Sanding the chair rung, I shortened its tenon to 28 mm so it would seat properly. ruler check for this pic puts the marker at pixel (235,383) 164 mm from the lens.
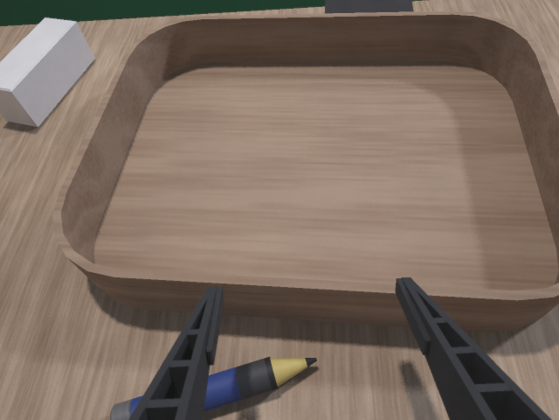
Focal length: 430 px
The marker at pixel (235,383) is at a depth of 164 mm.
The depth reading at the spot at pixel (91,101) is 283 mm.
